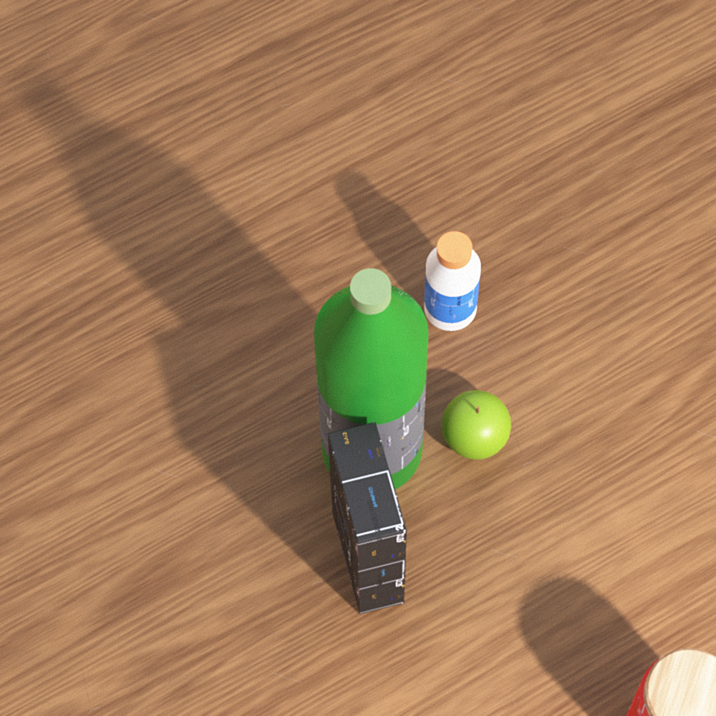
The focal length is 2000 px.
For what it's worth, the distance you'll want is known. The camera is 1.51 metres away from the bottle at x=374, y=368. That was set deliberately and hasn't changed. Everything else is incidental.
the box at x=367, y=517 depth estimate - 1.53 metres
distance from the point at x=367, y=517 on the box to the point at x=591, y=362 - 0.34 metres
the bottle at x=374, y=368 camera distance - 1.51 metres
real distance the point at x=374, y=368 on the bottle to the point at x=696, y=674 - 0.34 metres
